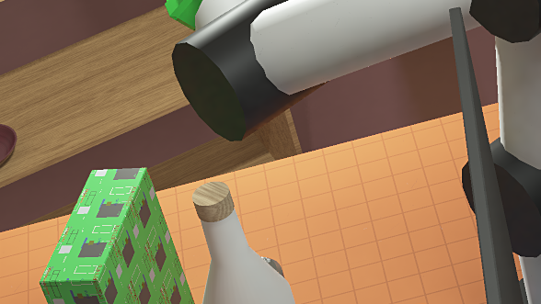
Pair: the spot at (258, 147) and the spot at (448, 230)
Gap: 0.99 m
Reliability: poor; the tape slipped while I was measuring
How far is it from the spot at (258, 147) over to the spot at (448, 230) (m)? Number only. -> 1.44
